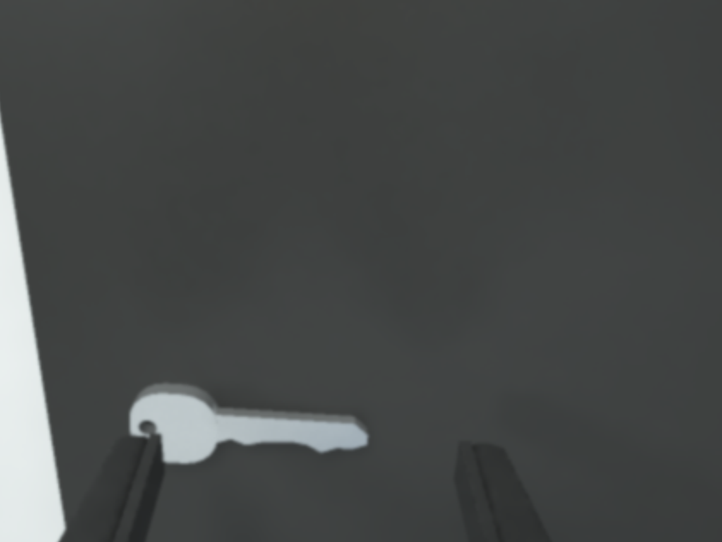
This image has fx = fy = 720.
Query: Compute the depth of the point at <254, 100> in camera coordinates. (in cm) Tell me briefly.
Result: 12.3cm from the camera.
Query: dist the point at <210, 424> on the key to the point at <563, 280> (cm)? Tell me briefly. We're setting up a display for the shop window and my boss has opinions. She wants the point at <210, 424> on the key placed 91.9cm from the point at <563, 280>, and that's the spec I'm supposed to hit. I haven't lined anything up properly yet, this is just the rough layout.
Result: Roughly 7.8cm in a straight line.
